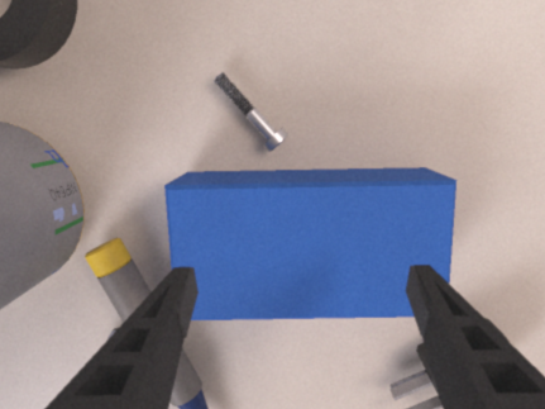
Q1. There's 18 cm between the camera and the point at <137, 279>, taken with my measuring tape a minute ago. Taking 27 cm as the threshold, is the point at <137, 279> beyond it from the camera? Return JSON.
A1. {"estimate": false}

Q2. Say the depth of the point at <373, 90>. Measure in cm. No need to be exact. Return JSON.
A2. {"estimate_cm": 17}

